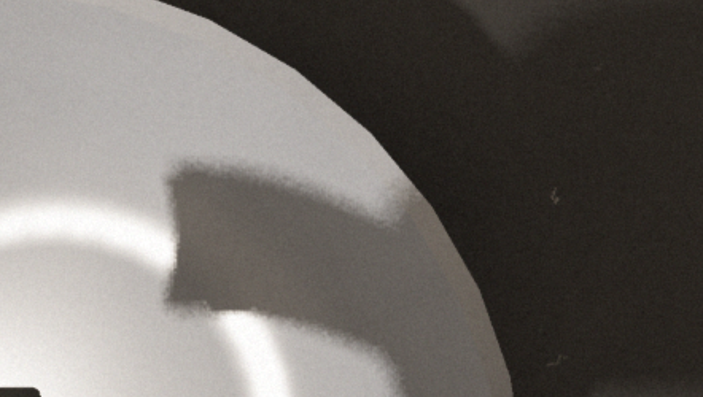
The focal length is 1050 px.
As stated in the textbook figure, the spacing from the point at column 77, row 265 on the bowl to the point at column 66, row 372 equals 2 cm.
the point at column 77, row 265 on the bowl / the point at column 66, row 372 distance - 2 cm
